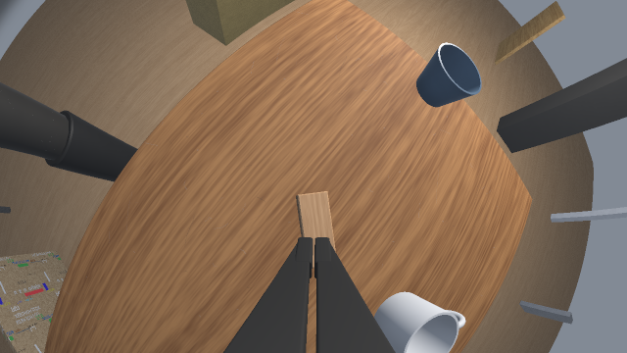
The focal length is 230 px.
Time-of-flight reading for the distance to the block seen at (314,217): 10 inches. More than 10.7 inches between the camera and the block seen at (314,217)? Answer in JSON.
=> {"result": false}
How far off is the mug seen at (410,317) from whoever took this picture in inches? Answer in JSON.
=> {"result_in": 8.4}
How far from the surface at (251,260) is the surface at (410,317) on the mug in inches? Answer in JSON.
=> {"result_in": 7.9}
